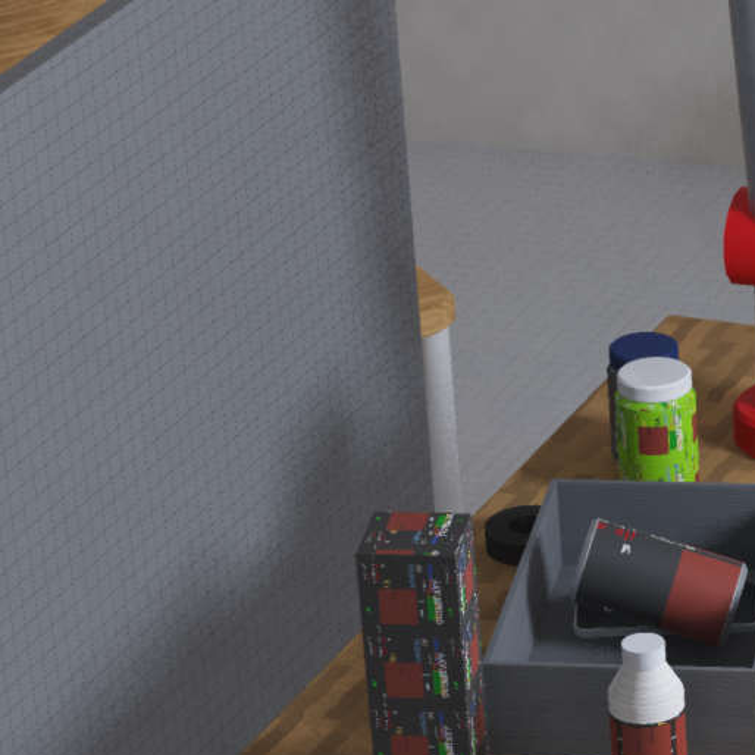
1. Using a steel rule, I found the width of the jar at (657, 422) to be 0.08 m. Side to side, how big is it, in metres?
0.08
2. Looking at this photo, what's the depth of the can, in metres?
4.37
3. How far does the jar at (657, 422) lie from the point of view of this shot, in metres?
4.66
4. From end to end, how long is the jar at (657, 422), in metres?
0.13
